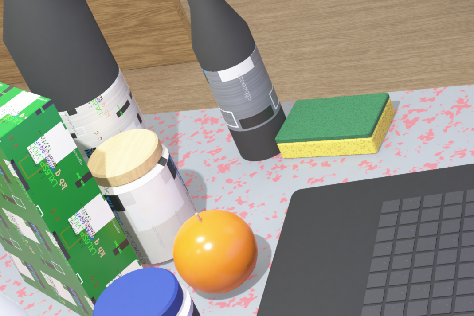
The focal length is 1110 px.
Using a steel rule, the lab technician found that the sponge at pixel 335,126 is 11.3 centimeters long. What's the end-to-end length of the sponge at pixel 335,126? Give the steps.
True span = 11.3 cm (your figure)
Answer: 11.3 cm
